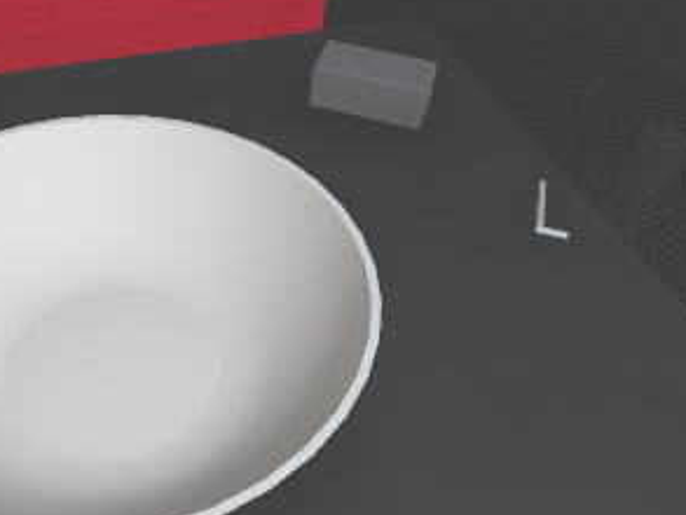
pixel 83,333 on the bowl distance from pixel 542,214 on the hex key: 20.2 cm
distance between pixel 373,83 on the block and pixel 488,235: 9.5 cm
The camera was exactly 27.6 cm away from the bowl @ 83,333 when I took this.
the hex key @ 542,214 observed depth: 35.9 cm
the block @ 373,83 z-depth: 38.7 cm
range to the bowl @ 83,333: 27.6 cm
